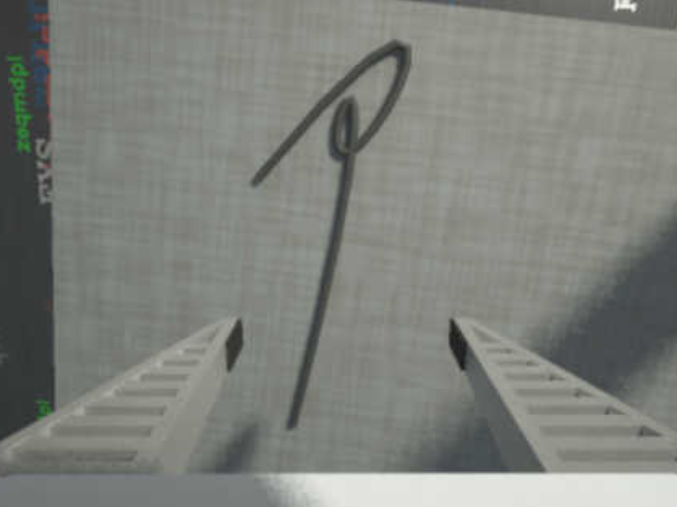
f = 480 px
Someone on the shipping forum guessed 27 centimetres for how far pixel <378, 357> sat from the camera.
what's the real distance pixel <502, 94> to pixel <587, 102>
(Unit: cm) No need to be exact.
4

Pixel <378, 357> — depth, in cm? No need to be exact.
24

